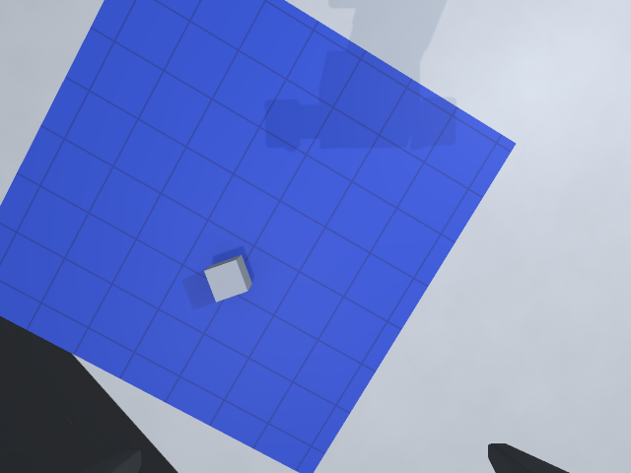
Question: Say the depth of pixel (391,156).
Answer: 16.2 inches

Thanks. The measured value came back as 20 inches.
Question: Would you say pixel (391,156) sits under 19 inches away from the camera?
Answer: no

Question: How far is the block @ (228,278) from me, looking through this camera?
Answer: 18.9 inches

